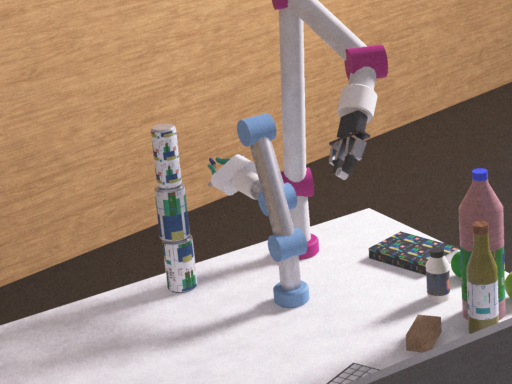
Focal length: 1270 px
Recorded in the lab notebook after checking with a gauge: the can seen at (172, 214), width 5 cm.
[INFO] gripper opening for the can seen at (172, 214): 5 cm
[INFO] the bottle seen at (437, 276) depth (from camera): 204 cm
